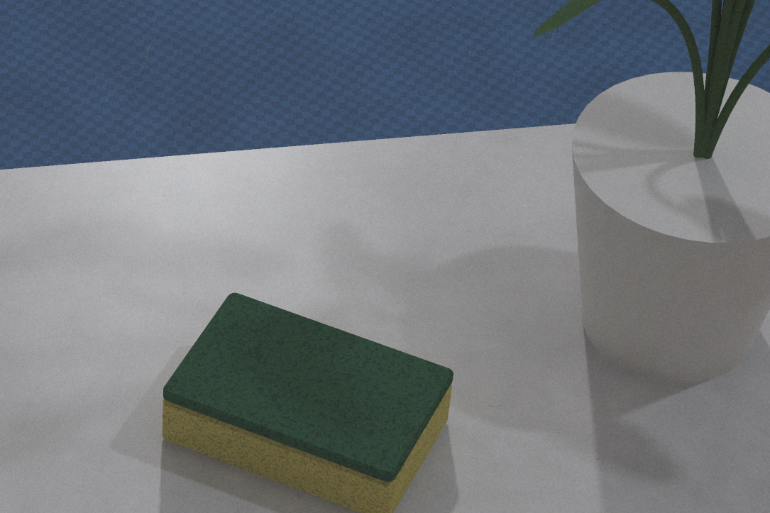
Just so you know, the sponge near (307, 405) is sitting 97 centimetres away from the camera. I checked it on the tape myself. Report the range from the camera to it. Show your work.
Depth = 97.0 cm (from the question)
No estimate is needed, so the answer is 97.0 cm.
